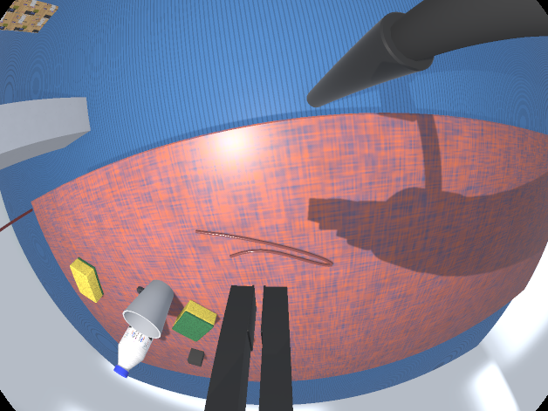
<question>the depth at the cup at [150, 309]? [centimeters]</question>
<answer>approximately 27.7 cm</answer>
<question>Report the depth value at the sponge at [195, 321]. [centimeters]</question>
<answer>approximately 33.9 cm</answer>
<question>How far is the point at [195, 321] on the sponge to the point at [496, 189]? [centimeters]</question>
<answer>approximately 67.8 cm</answer>
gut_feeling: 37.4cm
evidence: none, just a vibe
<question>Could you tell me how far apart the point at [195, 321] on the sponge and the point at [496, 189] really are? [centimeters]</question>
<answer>approximately 67.8 cm</answer>
